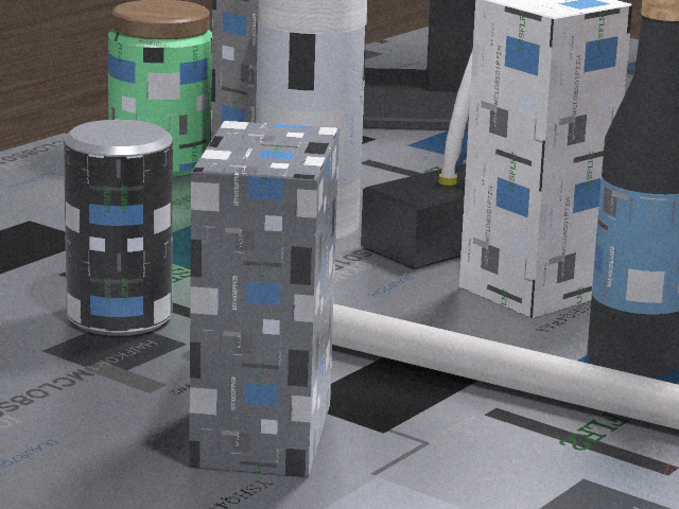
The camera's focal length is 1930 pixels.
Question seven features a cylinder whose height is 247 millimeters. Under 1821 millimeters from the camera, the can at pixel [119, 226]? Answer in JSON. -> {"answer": true}
